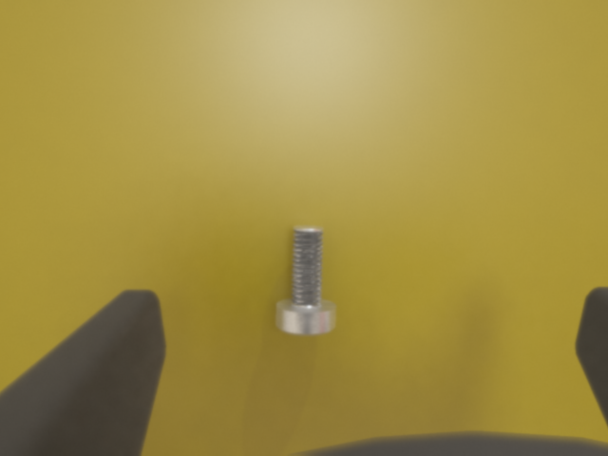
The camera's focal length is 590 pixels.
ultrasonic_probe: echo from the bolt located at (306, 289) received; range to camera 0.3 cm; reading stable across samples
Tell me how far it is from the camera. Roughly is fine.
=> Roughly 15 cm. The 0.3 cm figure must have the wrong number or unit.
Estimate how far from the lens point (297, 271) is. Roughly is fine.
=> About 15 cm.
